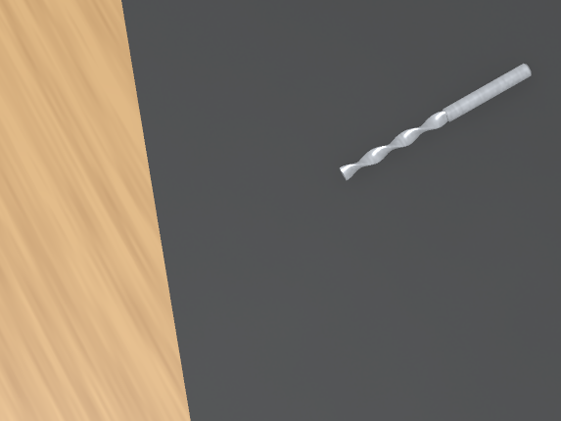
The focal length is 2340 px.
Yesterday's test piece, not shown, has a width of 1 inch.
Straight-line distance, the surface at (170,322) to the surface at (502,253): 3 inches.
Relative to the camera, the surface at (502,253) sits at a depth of 24 inches.
